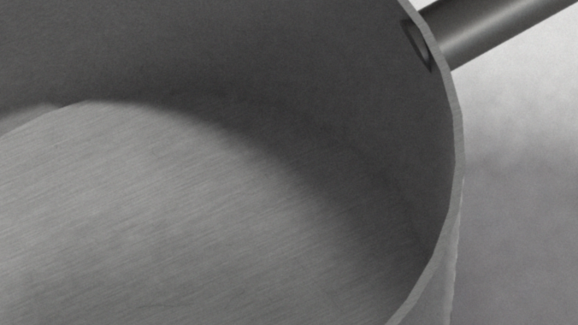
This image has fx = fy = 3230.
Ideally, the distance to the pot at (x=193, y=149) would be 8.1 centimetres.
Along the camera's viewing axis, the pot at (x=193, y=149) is 111.5 centimetres out.
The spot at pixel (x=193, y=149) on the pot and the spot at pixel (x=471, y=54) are 14.1 centimetres apart.
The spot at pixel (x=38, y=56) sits 109.6 centimetres from the camera.
